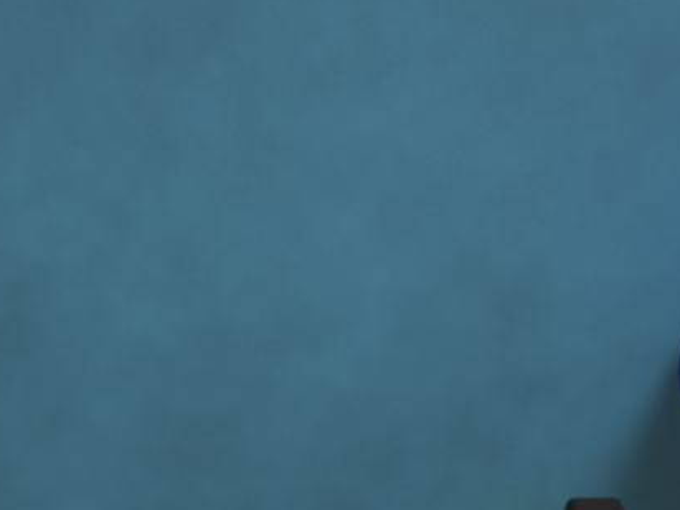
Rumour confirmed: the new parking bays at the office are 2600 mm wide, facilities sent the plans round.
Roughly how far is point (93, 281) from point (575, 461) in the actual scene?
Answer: A string stretched from point (93, 281) to point (575, 461) would measure 157 mm.
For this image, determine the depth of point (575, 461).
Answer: The range from the camera to point (575, 461) is 299 mm.
